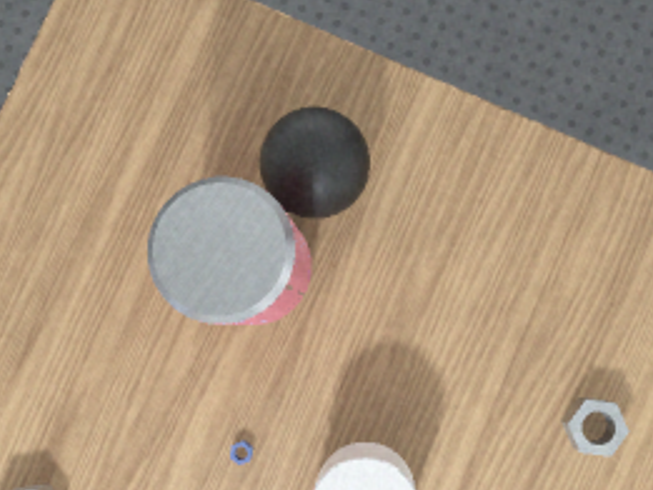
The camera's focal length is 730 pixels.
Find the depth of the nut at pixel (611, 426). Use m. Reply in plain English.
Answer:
Depth: 0.435 m.
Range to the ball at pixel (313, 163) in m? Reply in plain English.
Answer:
I'd estimate 0.408 m.
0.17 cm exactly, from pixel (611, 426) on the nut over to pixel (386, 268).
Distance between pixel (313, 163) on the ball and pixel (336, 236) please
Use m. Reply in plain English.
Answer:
0.074 m
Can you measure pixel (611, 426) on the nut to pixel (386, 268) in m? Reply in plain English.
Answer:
It looks closer to 0.169 m, so I'd double-check that 0.17 cm.
